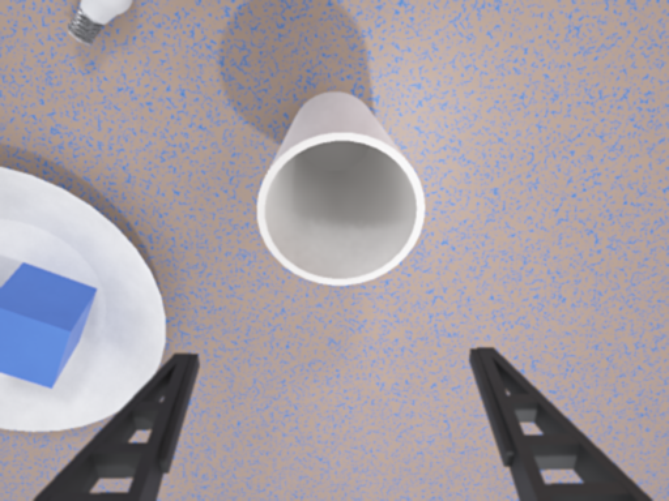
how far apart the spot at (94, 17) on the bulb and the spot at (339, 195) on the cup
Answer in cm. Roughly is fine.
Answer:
The distance is about 15 cm.
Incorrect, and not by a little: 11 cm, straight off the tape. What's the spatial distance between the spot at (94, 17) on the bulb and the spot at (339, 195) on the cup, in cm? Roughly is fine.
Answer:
From what you told me, 11 cm.
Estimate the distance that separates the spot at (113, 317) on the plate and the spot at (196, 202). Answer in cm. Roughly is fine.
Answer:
Straight line: 7 cm.
